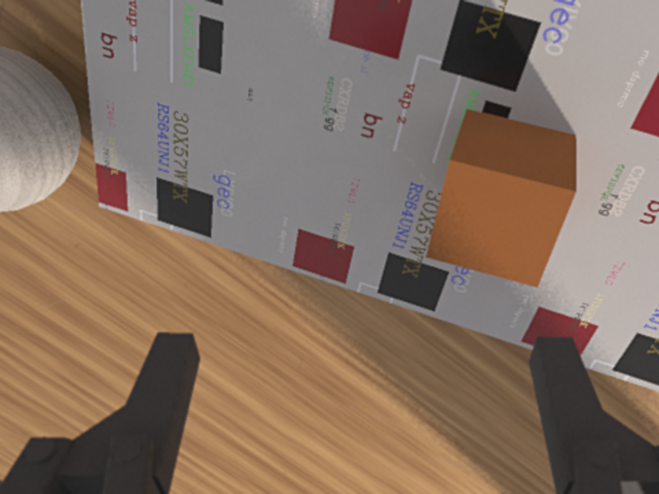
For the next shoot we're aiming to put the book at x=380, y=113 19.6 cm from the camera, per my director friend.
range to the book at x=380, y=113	18.6 cm
